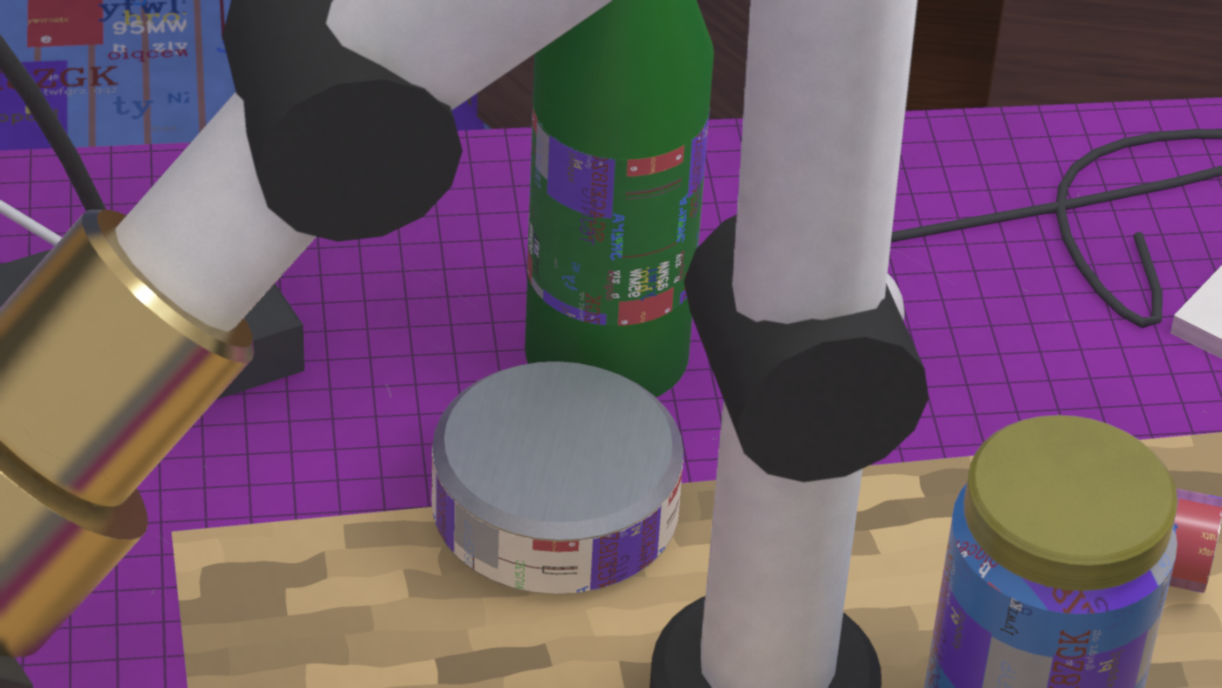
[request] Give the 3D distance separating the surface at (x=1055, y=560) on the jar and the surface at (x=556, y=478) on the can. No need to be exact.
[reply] ~20 cm
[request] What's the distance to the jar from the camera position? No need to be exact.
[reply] Close to 94 cm.
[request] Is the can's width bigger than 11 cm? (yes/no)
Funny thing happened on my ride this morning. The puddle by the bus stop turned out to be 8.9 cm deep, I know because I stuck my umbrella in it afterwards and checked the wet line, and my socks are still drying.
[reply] No
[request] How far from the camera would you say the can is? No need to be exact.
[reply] Around 108 cm.
